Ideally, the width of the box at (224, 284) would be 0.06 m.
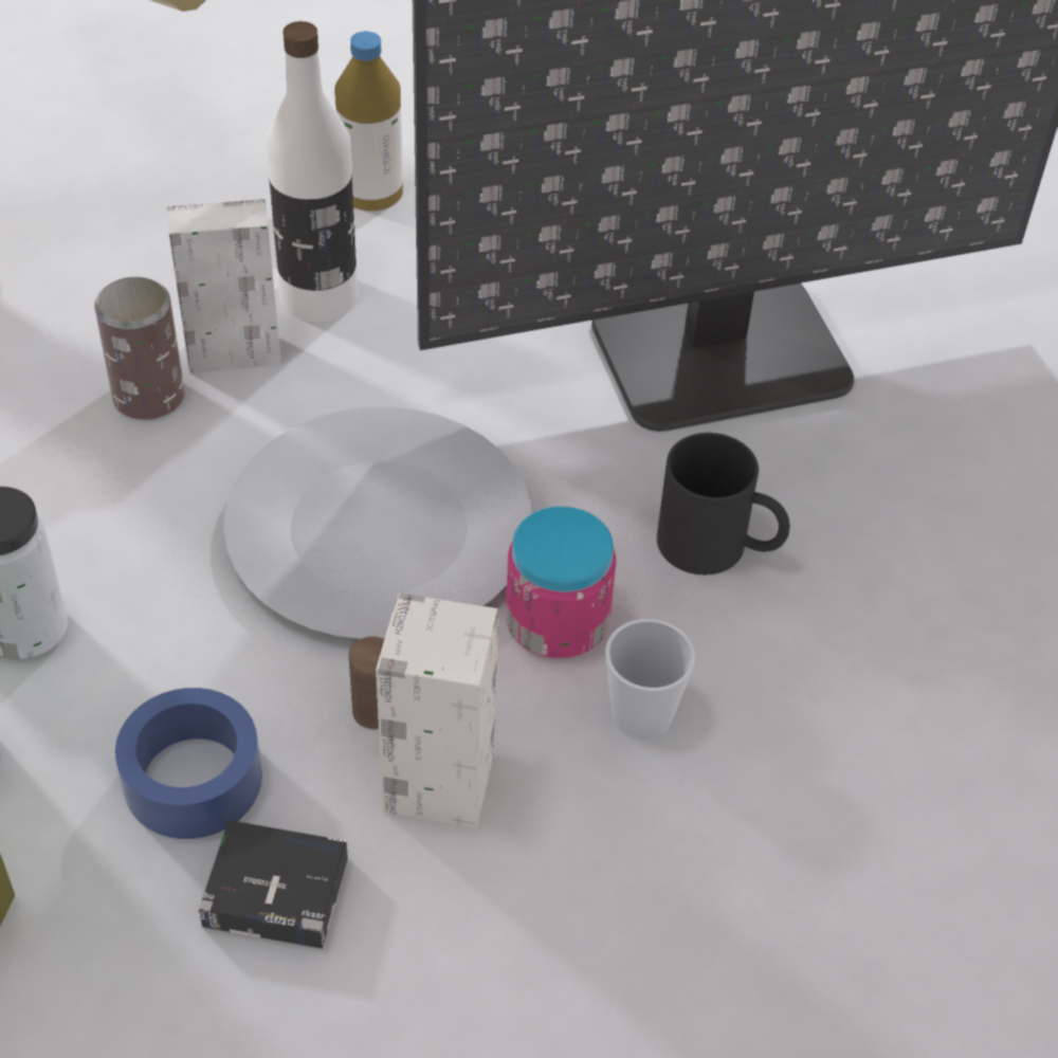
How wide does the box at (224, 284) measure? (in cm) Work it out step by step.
Distance from the camera ≈ 164.9 cm
Edges: (177, 289), (272, 280)
Size in pixels = √((272 − 177)² + (289 − 280)²) = 95 px
Focal length ≈ 1840 px
Actual size = distance from the camera × size in pixels / focal length = 164.9 × 95 / 1840 = 8.5 cm
